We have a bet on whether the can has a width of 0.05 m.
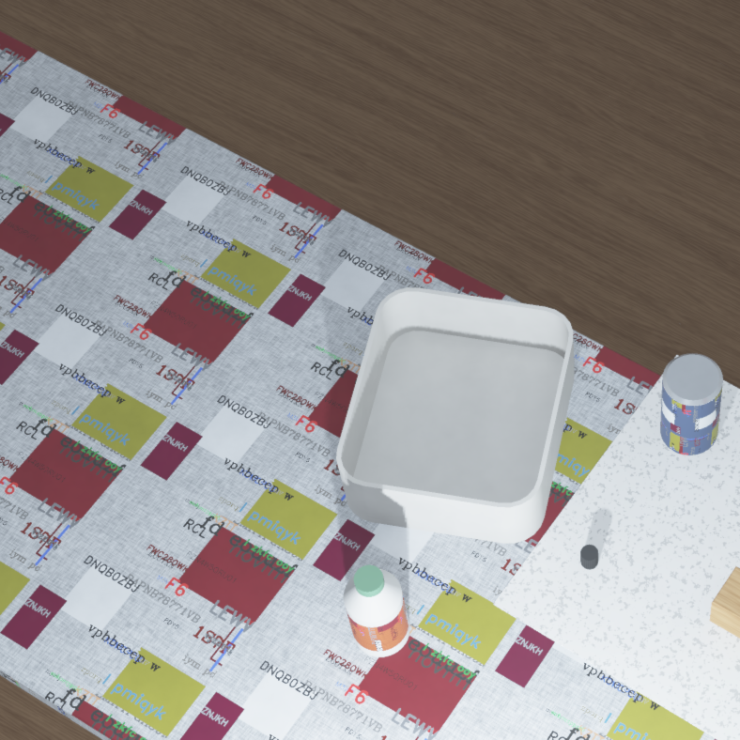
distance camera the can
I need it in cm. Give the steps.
Actual size: about 6.4 cm
Edge pixels: (661, 402), (719, 405)
Size in pixels = sqrt((719 - 661)^2 + (405 - 402)^2) = 58 px
Focal length: about 1950 px
Depth = focal length * actual size / size in pixels = 1950 * 6.4 / 58 = 215.2 cm
